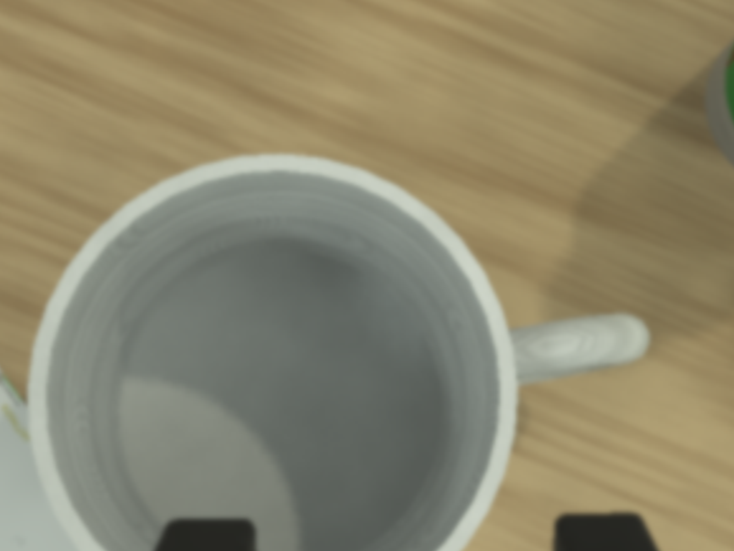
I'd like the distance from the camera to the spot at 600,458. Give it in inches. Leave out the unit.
11.5
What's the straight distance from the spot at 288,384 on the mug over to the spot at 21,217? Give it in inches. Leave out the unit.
3.2
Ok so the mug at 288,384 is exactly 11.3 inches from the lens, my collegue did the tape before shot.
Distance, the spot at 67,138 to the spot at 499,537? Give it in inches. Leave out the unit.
5.9
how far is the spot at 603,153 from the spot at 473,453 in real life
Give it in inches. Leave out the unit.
4.5
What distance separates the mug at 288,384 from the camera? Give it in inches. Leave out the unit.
11.3
